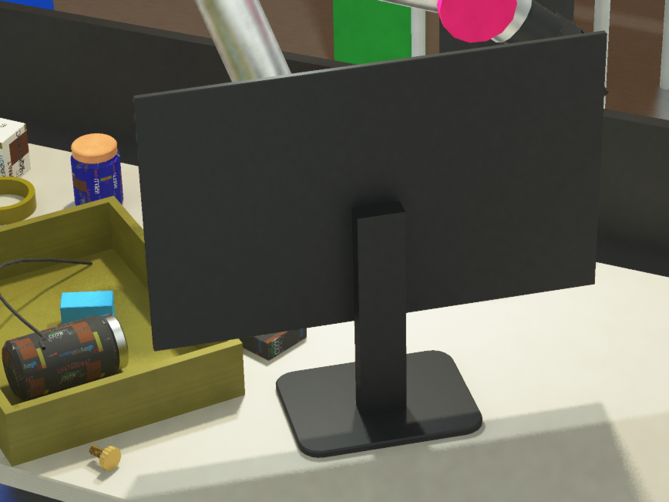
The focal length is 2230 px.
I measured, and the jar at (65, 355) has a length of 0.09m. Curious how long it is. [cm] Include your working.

Physical size ~ 9.0 cm (given)
Answer: 9.0 cm
